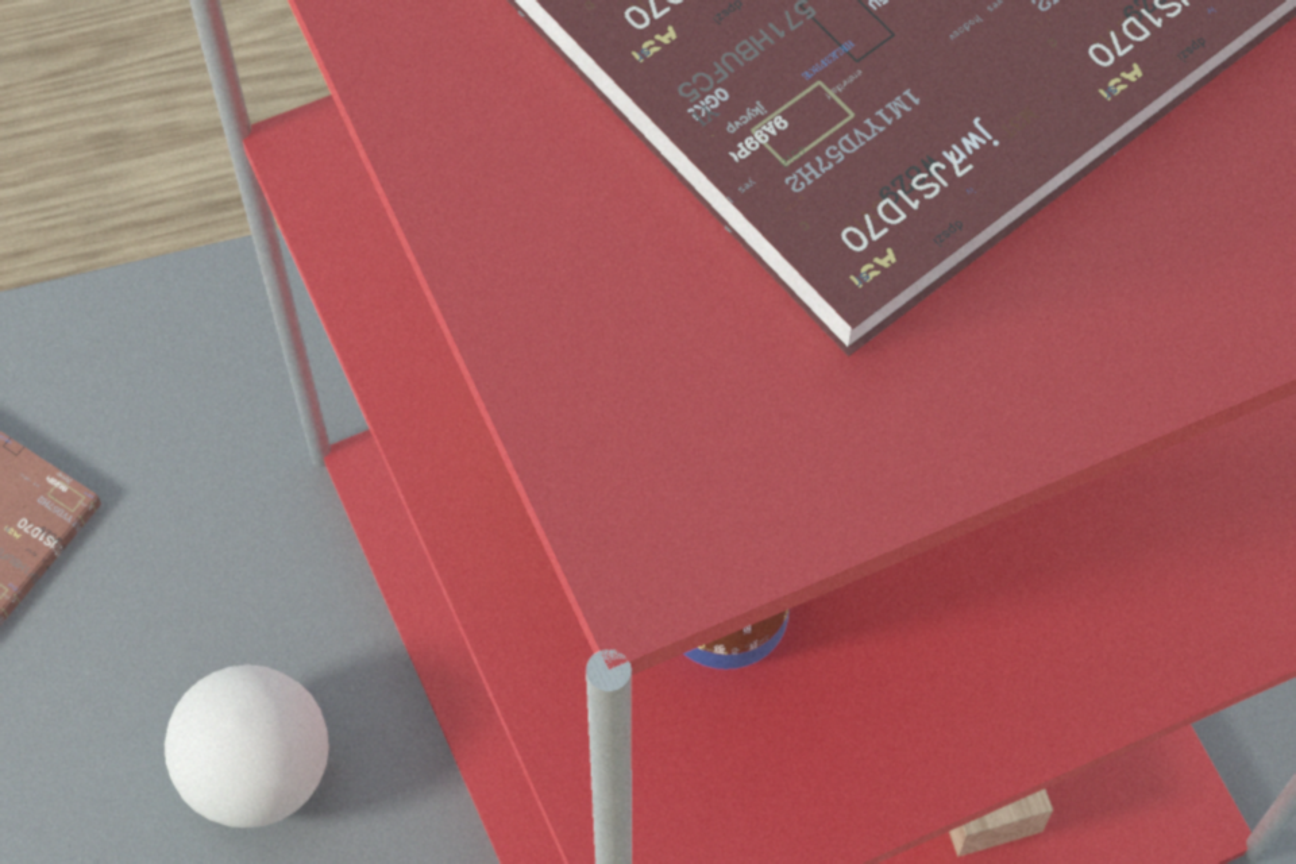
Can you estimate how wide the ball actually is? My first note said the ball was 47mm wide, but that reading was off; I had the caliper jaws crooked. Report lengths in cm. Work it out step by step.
Distance ~ 117.6 cm
Opposite edges: (189, 804), (304, 689)
Span in pixels = sqrt((304 - 189)**2 + (804 - 689)**2) = 163 px
Focal length ~ 2700 px
Actual span = distance * span in pixels / focal length = 117.6 * 163 / 2700 = 7.1 cm
